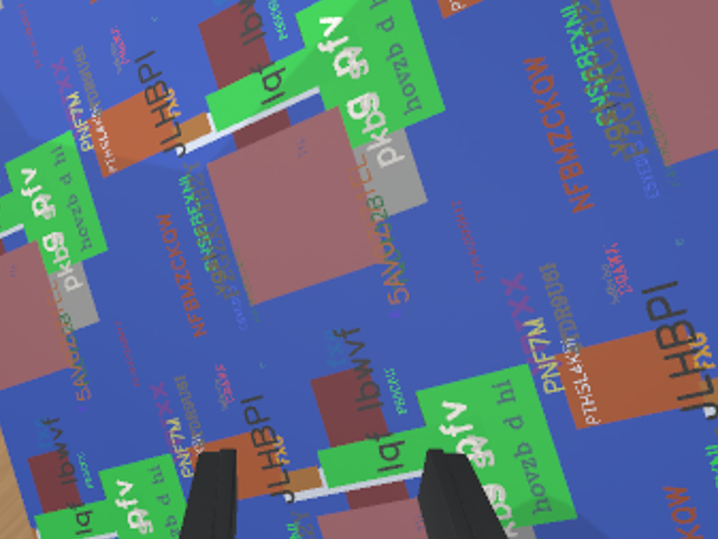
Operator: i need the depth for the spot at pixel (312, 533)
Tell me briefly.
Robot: About 10.8 cm.
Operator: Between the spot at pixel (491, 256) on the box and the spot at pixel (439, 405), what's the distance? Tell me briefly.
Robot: 2.6 cm
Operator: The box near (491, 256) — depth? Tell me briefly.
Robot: Estimated at 10.2 cm.
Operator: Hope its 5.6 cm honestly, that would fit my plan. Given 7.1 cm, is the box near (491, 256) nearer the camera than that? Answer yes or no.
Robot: No
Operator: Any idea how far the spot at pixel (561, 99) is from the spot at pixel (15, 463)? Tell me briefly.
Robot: About 12.7 cm, straight-line.
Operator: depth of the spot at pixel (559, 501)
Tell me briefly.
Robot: Somewhere near 10 cm.
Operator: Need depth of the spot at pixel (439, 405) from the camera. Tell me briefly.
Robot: It's roughly 10.4 cm from the lens.
